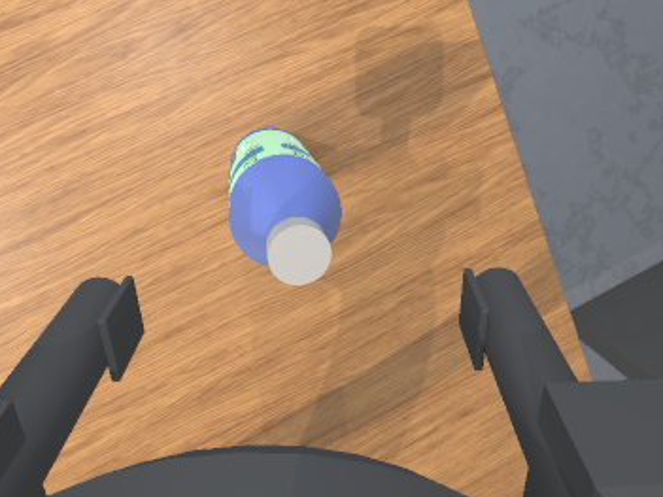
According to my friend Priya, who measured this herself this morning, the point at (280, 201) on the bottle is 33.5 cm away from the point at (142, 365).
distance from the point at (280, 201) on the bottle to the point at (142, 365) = 33.5 cm.
